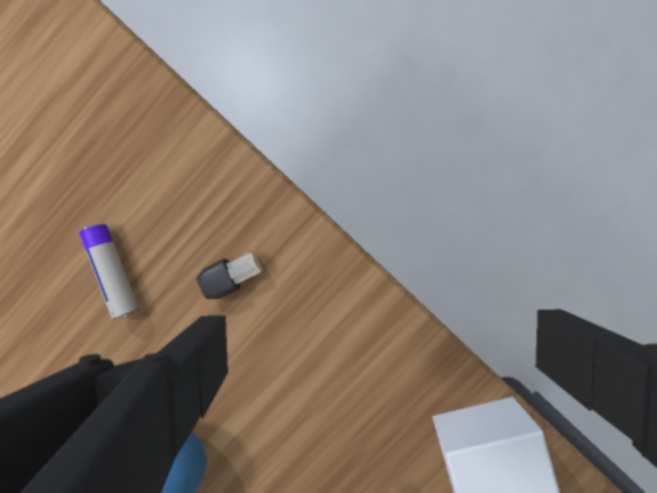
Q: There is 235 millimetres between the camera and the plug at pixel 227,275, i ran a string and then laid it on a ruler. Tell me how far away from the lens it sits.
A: 235 millimetres
